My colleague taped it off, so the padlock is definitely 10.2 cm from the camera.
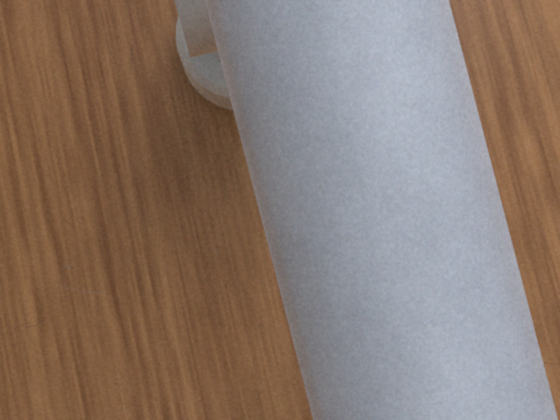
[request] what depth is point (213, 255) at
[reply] 56.7 cm
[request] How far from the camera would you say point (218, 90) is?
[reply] 54.8 cm
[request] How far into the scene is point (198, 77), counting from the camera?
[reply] 54.9 cm
